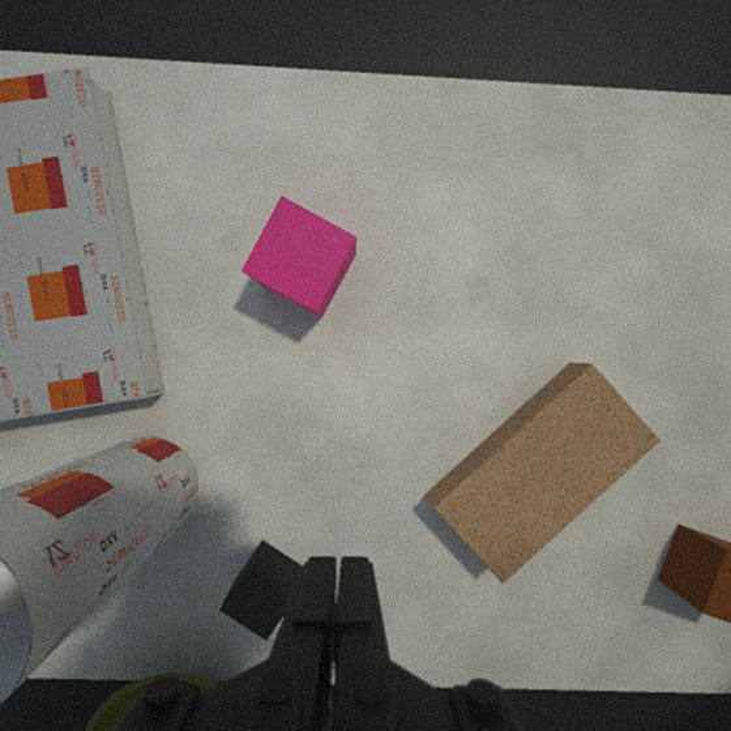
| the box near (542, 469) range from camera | 22.5 centimetres. |
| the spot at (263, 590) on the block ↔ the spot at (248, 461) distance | 6.5 centimetres. |
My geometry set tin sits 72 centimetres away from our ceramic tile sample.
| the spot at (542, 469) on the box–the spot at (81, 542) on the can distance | 19.6 centimetres. |
